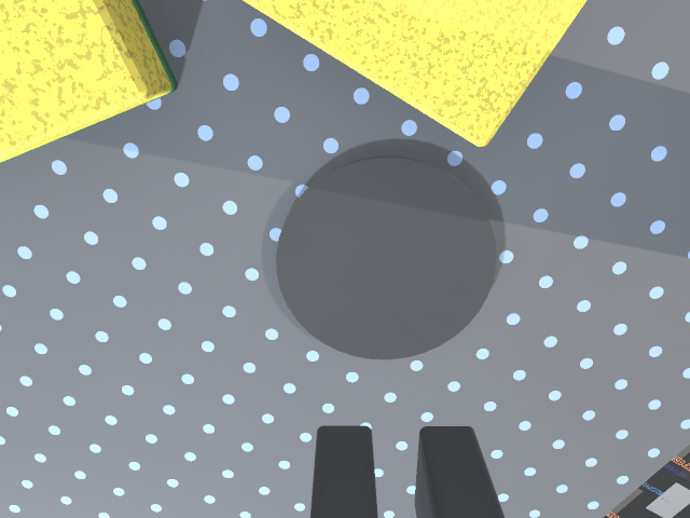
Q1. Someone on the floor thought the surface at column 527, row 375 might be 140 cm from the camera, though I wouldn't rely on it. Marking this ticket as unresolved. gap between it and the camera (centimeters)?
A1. 23.7 centimeters

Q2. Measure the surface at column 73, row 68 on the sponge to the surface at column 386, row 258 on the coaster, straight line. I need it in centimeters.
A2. 13 centimeters

